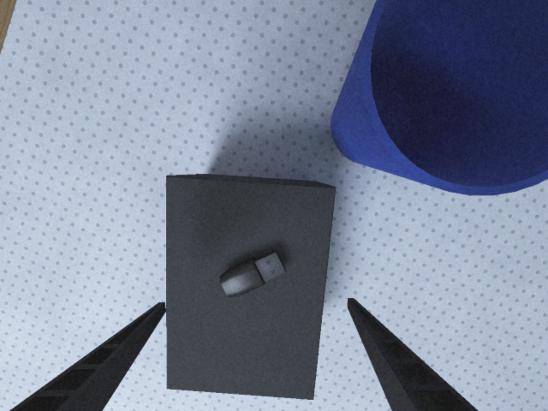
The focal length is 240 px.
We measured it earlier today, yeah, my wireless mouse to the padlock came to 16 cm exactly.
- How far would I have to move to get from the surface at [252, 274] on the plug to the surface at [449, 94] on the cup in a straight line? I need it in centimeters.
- 15 cm
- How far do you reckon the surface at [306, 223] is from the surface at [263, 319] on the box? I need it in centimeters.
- 6 cm
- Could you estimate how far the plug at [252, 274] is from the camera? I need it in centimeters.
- 11 cm
